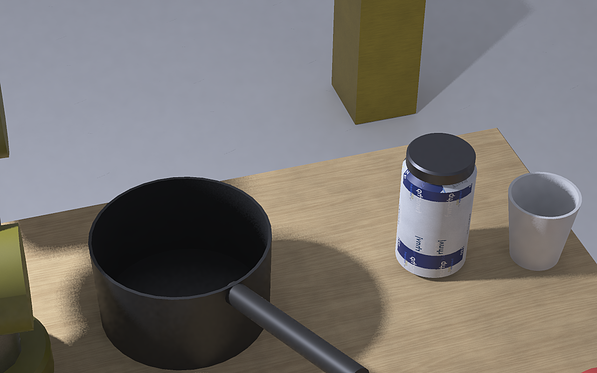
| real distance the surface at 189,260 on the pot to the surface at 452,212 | 0.27 m. |
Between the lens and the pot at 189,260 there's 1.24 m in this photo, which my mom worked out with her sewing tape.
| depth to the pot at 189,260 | 1.24 m. |
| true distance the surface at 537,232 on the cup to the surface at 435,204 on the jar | 0.11 m. |
